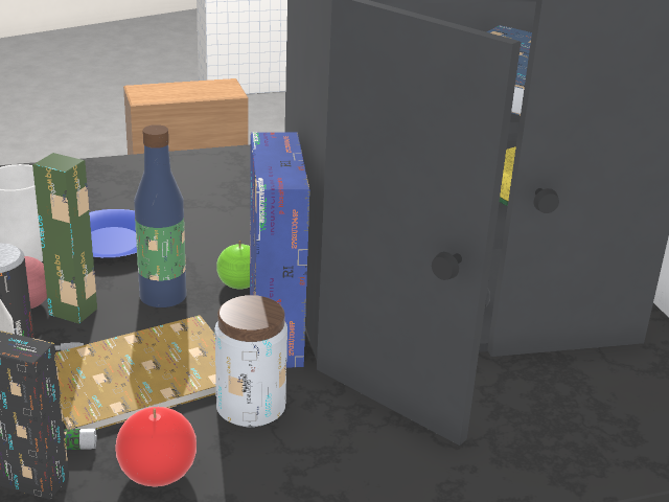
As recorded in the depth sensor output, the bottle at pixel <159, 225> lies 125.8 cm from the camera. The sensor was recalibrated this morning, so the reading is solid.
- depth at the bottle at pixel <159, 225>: 125.8 cm.
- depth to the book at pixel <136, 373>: 117.4 cm.
